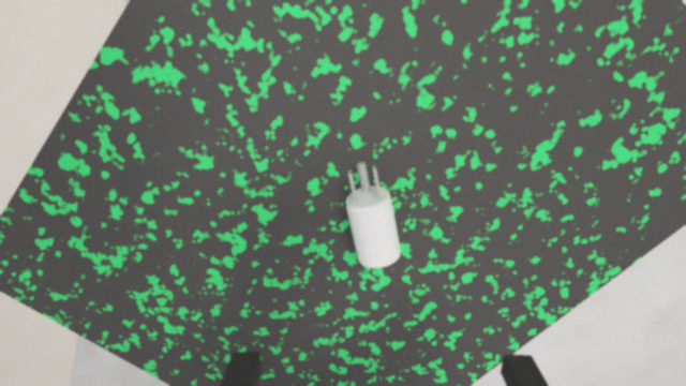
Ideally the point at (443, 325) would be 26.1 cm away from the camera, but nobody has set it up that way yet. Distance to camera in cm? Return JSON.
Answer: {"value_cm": 25.8}
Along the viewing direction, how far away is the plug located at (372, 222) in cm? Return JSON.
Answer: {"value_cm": 19.2}
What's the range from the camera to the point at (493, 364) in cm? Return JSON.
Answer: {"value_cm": 27.1}
